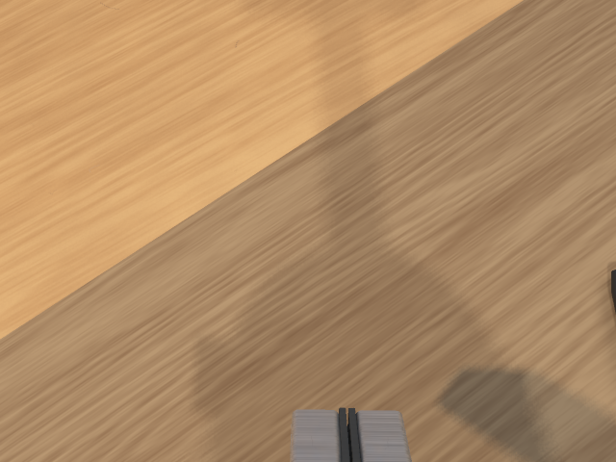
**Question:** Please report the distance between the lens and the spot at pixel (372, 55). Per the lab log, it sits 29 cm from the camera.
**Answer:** It's 29 cm away.

